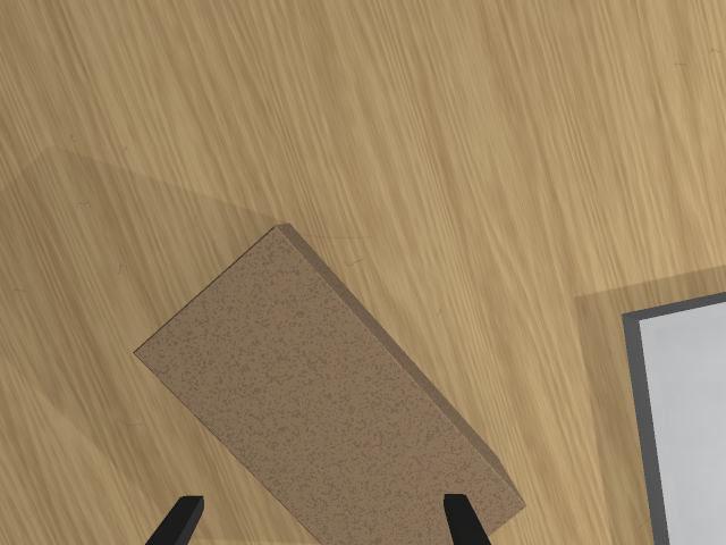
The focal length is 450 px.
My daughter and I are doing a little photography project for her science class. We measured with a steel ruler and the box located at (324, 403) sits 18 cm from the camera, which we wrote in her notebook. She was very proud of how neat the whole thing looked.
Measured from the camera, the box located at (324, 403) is 18 cm away.
